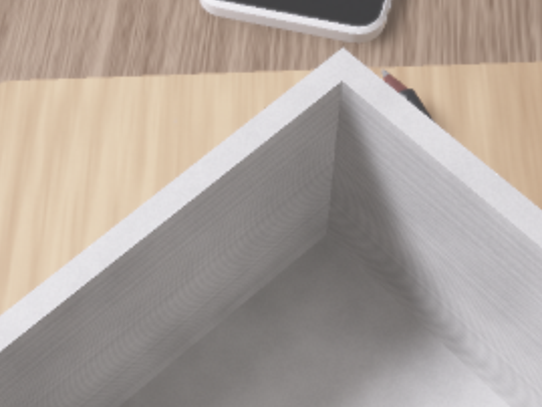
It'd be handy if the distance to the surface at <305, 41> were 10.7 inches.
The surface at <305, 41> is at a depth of 13.2 inches.
